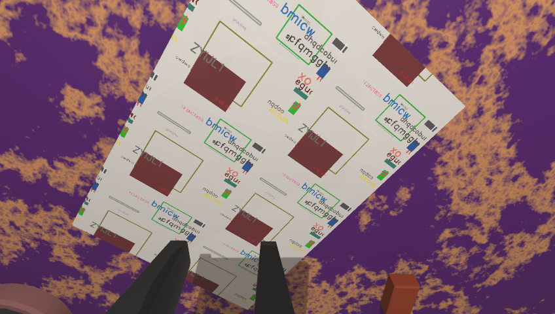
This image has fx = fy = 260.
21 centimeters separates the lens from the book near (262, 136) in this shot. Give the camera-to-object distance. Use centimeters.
The depth is 21 centimeters.

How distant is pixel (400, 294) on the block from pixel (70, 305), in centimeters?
I get 44 centimeters.

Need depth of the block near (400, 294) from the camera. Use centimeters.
The camera is 32 centimeters from the block near (400, 294).

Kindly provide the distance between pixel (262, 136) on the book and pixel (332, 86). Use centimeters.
7 centimeters

